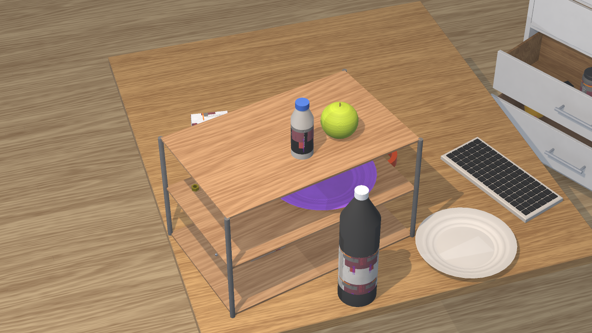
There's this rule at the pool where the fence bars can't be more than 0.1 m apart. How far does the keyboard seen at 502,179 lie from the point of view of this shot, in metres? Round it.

Approximately 2.8 m.

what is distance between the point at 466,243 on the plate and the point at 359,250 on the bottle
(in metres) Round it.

About 0.4 m apart.

